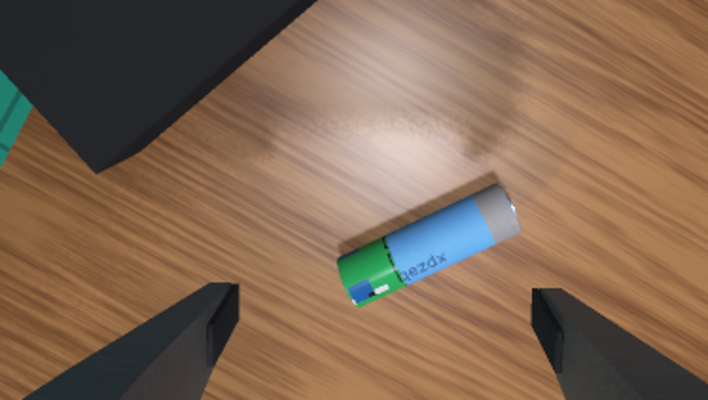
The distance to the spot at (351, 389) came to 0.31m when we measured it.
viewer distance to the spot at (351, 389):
0.31m
